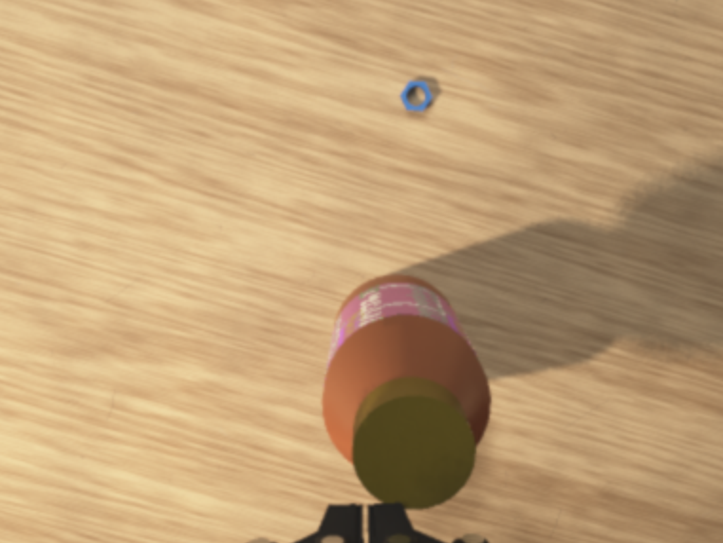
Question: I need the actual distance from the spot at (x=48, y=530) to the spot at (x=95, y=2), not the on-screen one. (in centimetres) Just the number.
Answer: 20.7

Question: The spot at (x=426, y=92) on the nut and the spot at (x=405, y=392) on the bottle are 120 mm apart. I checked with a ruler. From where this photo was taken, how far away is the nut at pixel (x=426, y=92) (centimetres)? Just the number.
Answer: 24.4

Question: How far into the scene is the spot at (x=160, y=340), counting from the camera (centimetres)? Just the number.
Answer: 26.8

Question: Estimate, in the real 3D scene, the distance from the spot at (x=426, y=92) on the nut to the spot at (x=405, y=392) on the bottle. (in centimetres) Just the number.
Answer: 12

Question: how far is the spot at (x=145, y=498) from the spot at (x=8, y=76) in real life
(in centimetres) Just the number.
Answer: 16.9

